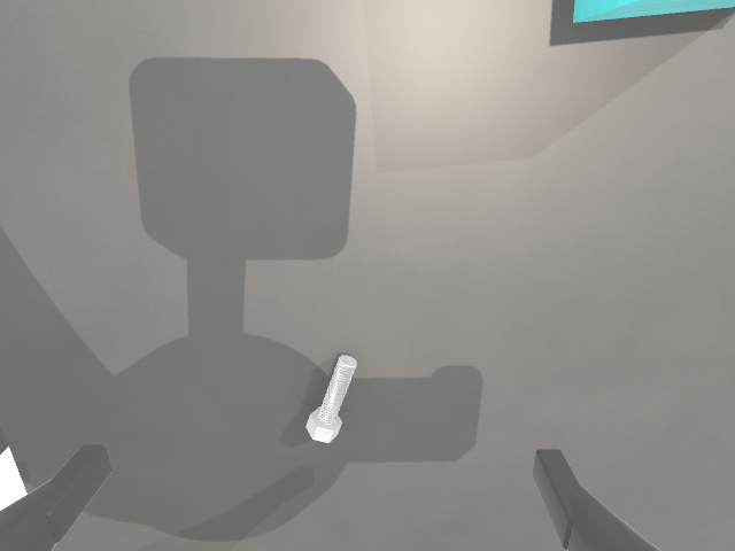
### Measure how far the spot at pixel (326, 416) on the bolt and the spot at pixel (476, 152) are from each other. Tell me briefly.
About 3.5 in apart.

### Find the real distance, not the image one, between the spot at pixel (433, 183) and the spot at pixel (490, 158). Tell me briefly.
Roughly 0.6 in.

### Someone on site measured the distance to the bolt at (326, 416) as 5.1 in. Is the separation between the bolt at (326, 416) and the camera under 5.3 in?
Yes

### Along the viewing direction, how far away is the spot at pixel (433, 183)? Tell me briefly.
4.3 in from the camera.

